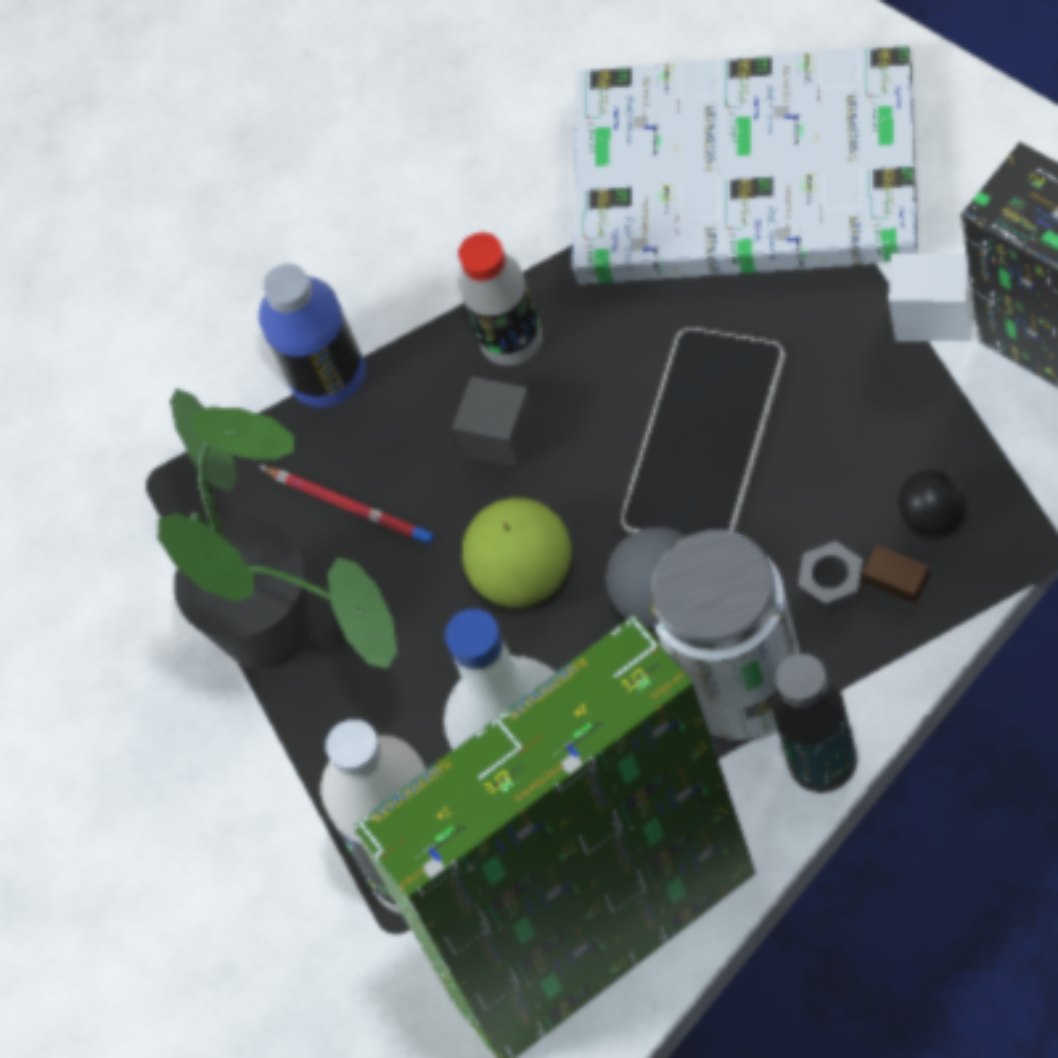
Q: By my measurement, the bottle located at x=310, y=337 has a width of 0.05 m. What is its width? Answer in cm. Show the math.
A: Actual span = 5.0 cm (your figure)
No estimate is needed, so the answer is 5.0 cm.
